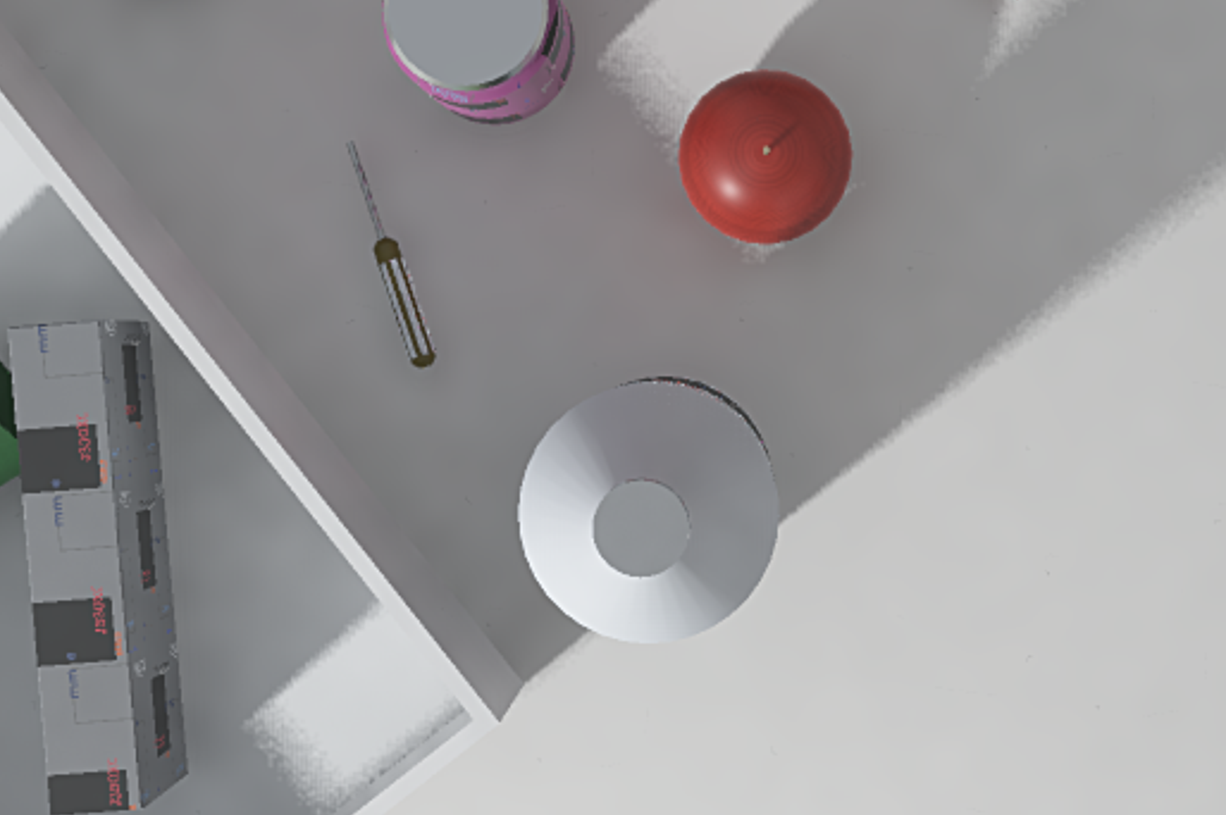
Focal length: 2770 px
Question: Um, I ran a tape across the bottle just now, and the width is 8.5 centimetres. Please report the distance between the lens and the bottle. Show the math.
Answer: Actual span = 8.5 cm (as stated)
Opposite edges: (525, 554), (772, 471)
Apparent span = √((772 − 525)² + (554 − 471)²) = 261 px
Distance from the camera = focal length × actual span ÷ apparent span = 2770 × 8.5 ÷ 261 = 90.2 cm
